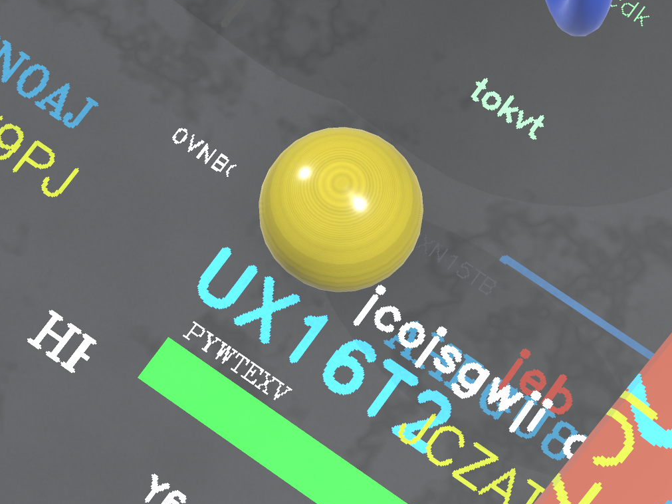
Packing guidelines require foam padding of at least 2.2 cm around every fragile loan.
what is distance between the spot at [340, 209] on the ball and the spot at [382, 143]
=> 2.3 cm.
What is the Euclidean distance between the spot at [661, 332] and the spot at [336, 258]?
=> 8.7 cm.
